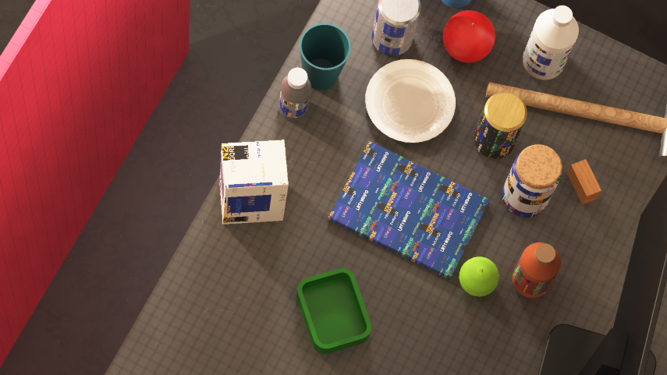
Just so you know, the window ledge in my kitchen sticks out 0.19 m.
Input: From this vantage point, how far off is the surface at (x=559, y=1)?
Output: Looks like 3.74 m.
